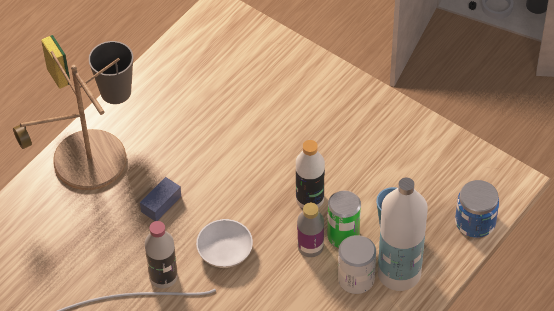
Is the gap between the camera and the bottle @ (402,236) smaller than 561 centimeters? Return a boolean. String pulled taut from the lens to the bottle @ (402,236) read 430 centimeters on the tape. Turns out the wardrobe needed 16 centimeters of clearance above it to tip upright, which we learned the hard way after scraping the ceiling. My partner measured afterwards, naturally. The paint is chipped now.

true

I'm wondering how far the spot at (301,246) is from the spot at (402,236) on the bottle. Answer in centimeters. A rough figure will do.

35

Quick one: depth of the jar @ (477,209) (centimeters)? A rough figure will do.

450

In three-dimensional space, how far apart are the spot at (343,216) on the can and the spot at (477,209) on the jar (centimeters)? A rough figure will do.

36

